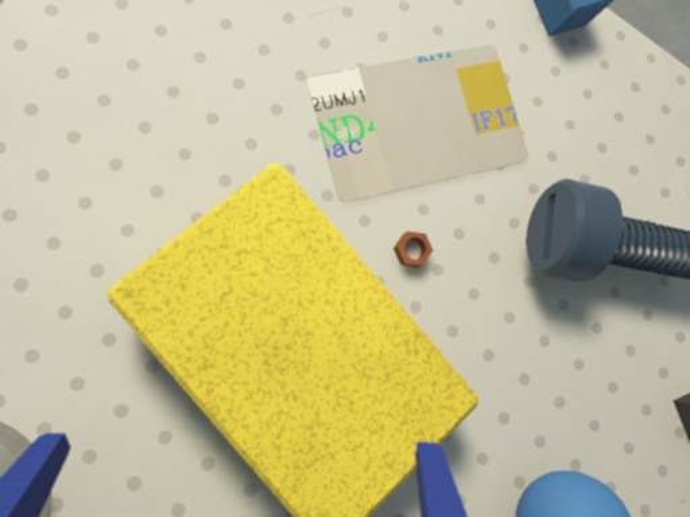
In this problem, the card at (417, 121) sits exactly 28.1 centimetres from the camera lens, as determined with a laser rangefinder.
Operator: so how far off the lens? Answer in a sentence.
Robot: The card at (417, 121) has a depth from the camera of 28.1 centimetres.
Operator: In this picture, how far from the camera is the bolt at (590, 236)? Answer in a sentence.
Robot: Seen from the camera, the bolt at (590, 236) lies at a depth of 23.7 centimetres.
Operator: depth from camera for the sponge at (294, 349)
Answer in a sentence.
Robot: The camera sees the sponge at (294, 349) at a depth of 21.2 centimetres.
